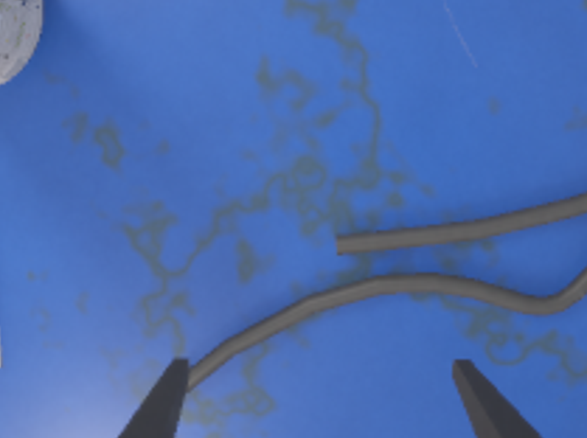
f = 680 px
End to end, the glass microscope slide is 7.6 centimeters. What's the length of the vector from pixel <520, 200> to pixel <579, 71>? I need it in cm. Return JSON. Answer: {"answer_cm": 4.7}
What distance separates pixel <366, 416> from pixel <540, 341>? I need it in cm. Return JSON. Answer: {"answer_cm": 6.8}
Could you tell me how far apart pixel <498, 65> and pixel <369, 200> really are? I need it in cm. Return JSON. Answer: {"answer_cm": 6.1}
